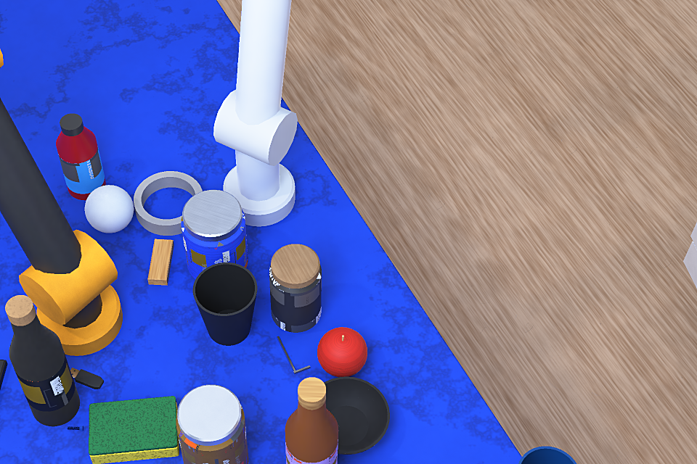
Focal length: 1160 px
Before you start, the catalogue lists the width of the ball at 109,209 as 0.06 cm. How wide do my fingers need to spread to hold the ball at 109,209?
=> About 0.06 m, going by the photo. Is 0.06 cm a typo?
